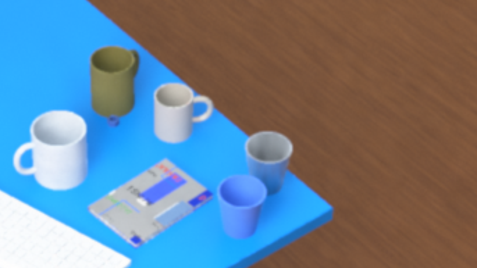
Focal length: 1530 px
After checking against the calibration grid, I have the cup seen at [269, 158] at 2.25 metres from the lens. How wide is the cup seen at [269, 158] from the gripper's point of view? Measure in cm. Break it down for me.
Distance ≈ 225.0 cm (as stated)
Opposite edges: (246, 157), (285, 168)
Apparent span = √((285 − 246)² + (168 − 157)²) = 41 px
True span = distance × apparent span ÷ focal length = 225.0 × 41 ÷ 1530 = 6.0 cm
